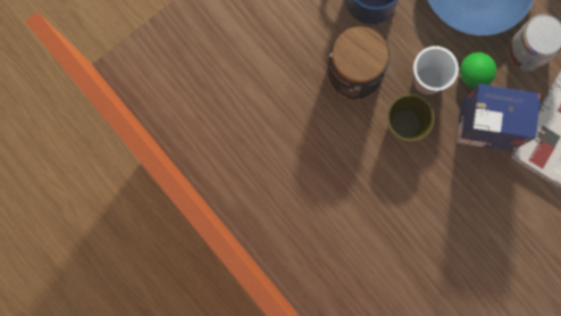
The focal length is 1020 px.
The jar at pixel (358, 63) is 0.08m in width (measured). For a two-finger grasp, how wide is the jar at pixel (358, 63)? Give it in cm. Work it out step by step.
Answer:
Actual size = 8.0 cm (from the question)
There's nothing to calculate: the width is 8.0 cm.
